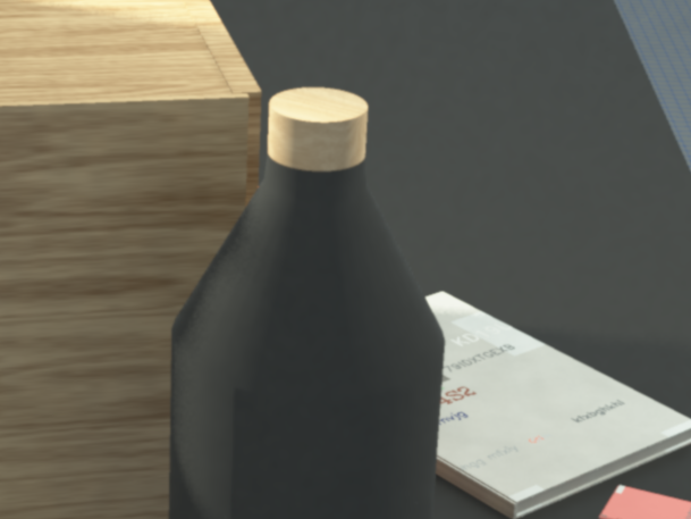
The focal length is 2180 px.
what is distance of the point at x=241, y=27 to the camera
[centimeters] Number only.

171.9

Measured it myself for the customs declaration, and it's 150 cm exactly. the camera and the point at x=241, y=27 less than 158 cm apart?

yes

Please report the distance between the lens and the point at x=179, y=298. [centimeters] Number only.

68.3

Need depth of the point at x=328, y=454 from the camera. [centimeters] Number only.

58.3

